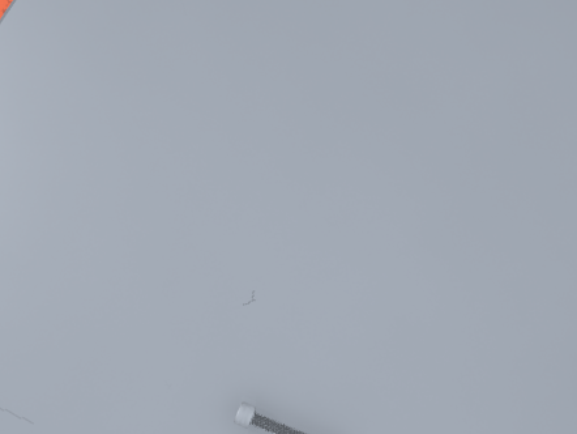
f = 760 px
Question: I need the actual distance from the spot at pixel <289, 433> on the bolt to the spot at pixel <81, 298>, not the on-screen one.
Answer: 6.6 cm

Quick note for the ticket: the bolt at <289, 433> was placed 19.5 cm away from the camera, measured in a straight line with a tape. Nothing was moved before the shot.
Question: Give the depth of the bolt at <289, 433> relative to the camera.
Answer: 19.5 cm

